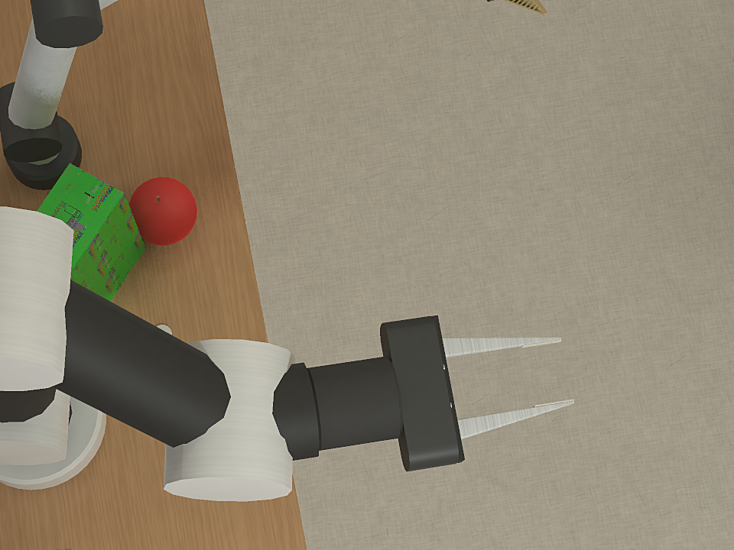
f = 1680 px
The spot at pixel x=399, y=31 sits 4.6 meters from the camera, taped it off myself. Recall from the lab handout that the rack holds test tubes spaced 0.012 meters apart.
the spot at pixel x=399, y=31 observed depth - 4.6 meters
